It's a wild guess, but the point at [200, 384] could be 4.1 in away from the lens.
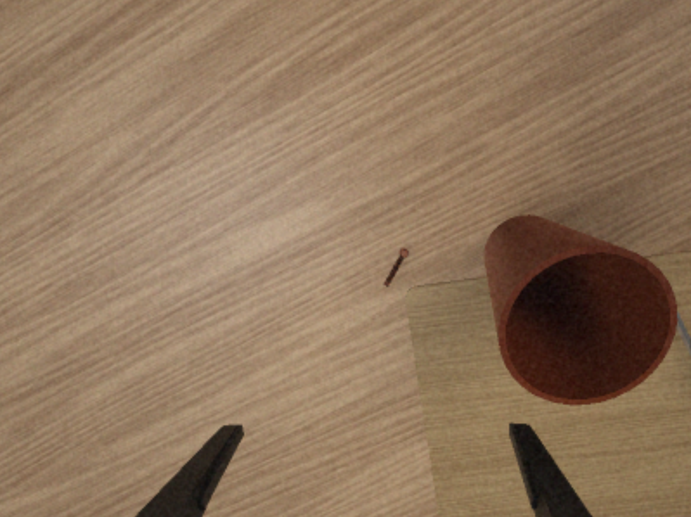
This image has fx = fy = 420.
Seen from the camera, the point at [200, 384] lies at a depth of 12.8 in.
